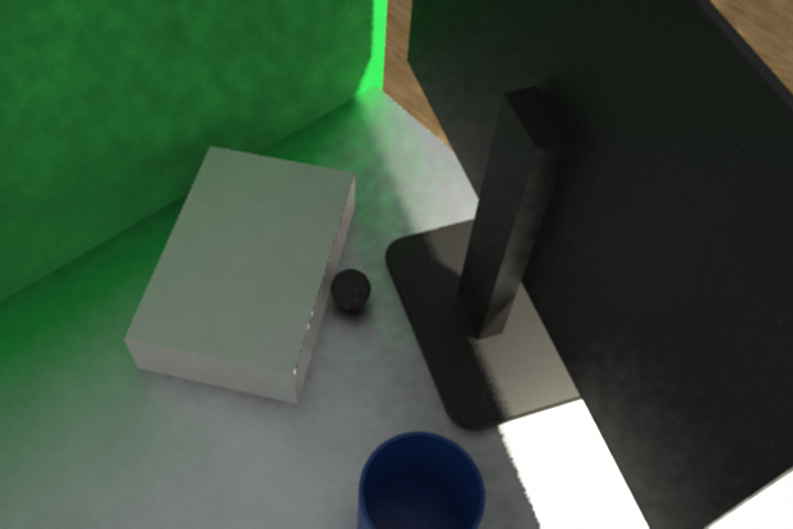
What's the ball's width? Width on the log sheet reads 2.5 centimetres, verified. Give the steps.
Physical size ≈ 2.5 cm (given)
So the width is 2.5 cm.
